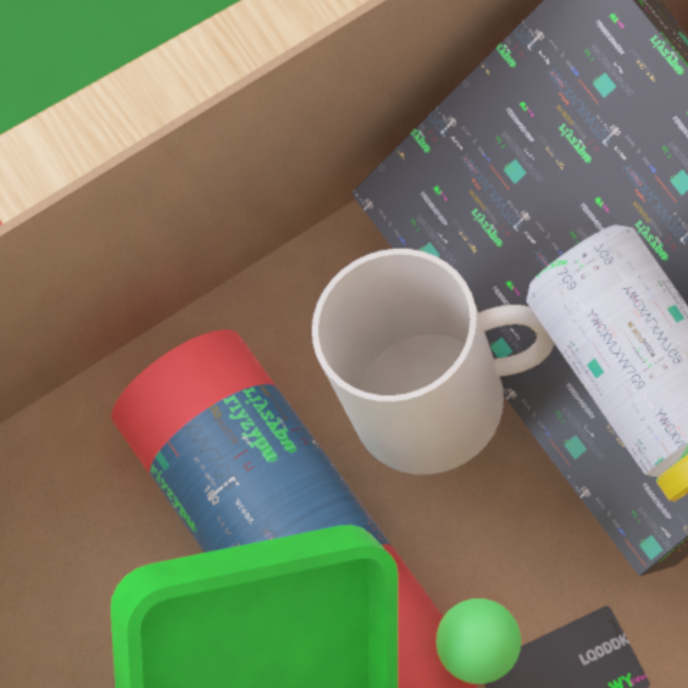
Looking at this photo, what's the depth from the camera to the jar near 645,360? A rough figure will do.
approximately 1.13 m

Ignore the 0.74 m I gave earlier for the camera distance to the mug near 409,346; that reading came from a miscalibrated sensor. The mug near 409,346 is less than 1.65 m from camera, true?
yes

